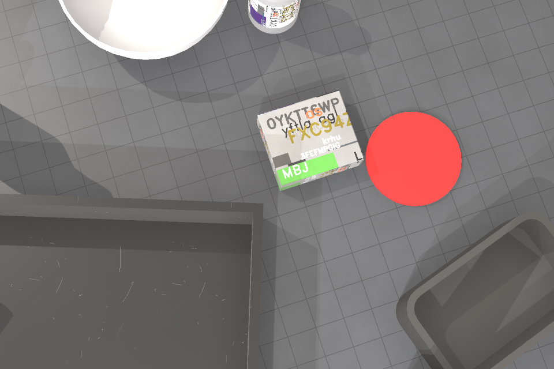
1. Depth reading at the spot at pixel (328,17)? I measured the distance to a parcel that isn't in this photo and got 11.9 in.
About 33.3 in
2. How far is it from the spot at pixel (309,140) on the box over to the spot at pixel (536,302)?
About 10.8 in
